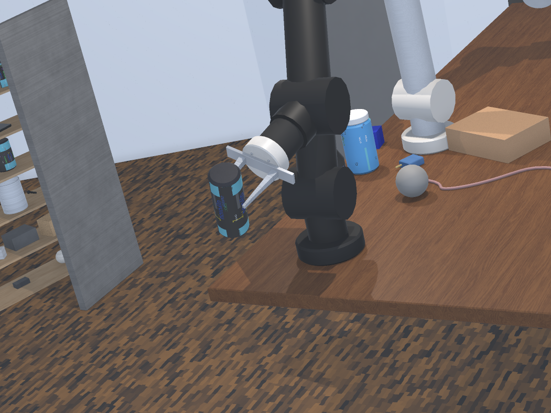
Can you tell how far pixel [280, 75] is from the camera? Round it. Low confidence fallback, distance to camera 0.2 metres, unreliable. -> It's 5.1 metres away.
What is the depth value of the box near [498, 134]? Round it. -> The box near [498, 134] sits about 2.4 metres away.
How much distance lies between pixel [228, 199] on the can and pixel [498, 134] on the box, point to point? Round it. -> Somewhere around 0.8 metres.
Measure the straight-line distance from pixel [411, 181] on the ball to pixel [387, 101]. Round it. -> The distance is about 1.9 metres.
